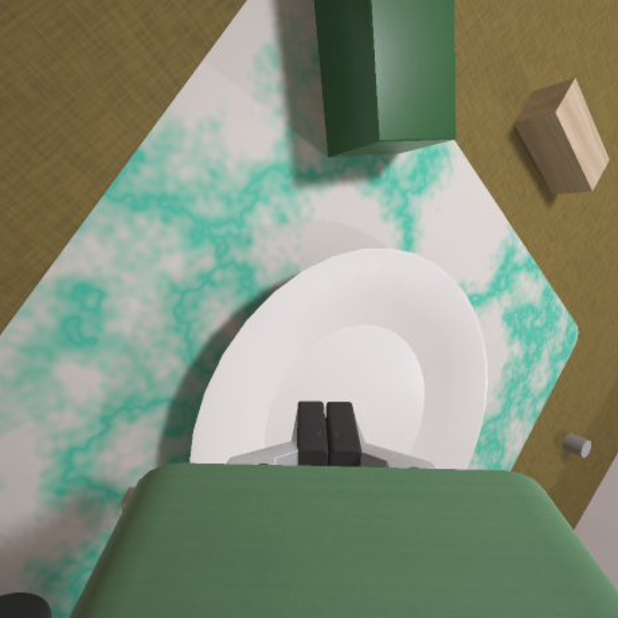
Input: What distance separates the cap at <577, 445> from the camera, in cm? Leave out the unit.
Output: 44
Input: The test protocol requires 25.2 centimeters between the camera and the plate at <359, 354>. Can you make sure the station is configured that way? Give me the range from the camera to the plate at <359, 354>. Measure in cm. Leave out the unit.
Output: 27.1
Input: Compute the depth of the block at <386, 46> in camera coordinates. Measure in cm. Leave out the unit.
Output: 19.6
